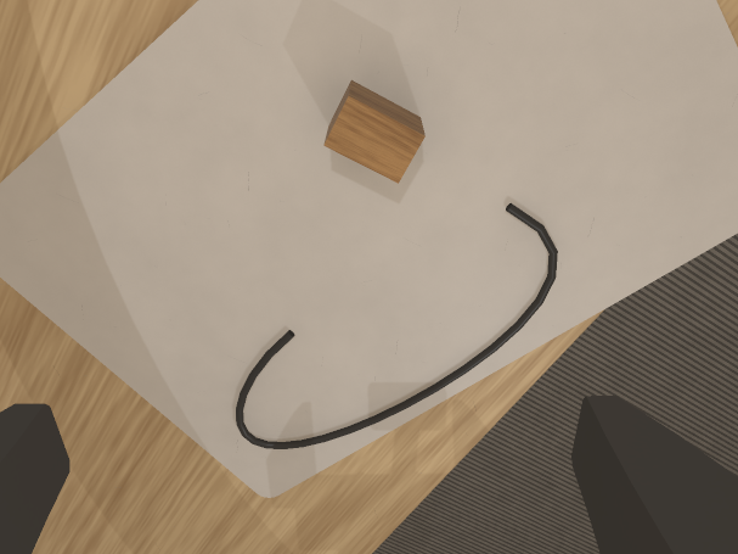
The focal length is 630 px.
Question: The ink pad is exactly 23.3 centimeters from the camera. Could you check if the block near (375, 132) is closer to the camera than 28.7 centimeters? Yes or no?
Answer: No.

